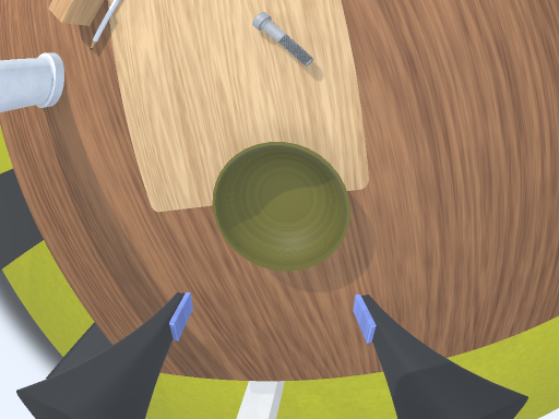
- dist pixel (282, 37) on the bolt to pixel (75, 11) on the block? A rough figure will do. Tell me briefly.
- roughly 28 cm
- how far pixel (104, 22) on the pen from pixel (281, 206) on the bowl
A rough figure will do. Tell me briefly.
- About 34 cm apart.
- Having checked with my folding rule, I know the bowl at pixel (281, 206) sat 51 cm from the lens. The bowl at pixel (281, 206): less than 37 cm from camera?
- No
